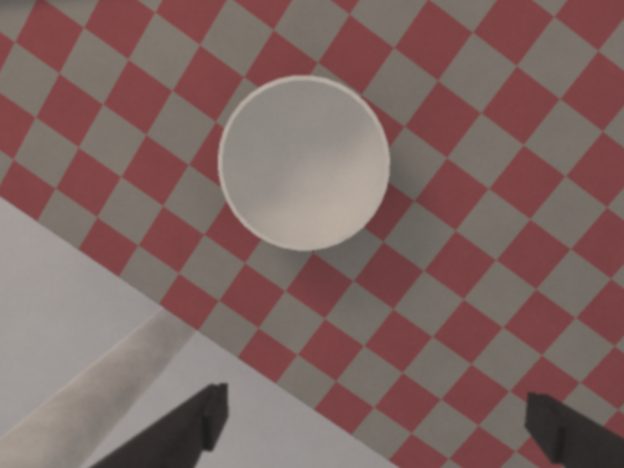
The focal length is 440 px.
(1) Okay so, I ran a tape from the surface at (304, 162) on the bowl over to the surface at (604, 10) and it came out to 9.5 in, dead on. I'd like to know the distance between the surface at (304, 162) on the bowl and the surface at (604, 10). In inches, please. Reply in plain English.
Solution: The stated value is 9.5 in.
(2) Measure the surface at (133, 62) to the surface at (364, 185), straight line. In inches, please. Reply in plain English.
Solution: Straight line: 8 in.
